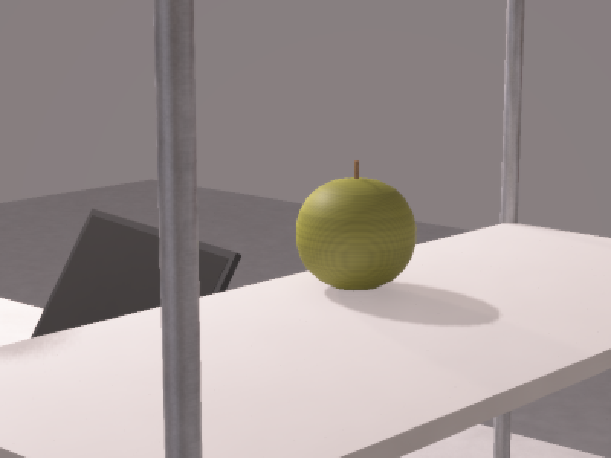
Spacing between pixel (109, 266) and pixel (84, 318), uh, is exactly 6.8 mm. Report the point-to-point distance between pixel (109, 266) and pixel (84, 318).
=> 6.8 mm can't be right. It looks like about 6.8cm.
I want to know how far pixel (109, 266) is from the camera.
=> 165.2cm.
